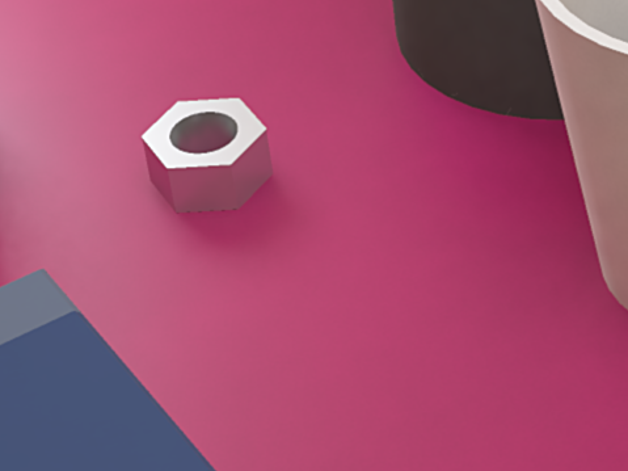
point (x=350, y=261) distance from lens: 54.2 centimetres
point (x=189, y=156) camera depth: 55.6 centimetres
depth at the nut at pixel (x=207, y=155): 55.6 centimetres
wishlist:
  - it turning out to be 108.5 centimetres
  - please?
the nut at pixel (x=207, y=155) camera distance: 55.6 centimetres
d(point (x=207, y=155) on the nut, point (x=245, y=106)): 2 centimetres
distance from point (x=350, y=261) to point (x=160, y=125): 6 centimetres
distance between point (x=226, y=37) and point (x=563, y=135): 9.8 centimetres
